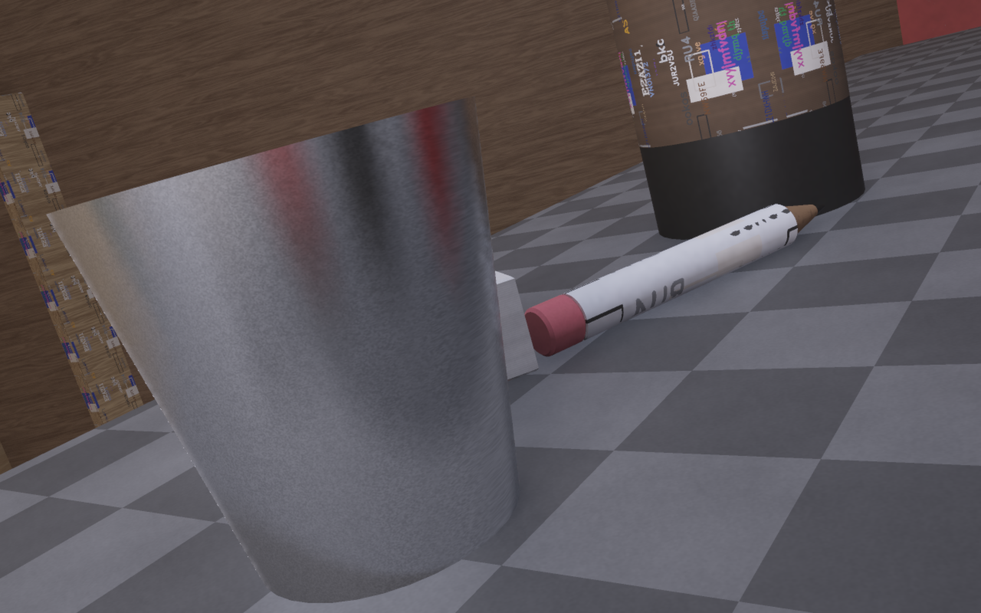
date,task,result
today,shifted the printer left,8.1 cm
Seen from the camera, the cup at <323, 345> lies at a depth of 13 cm.
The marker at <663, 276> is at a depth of 26.4 cm.
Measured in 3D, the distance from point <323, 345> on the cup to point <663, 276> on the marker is 15.6 cm.
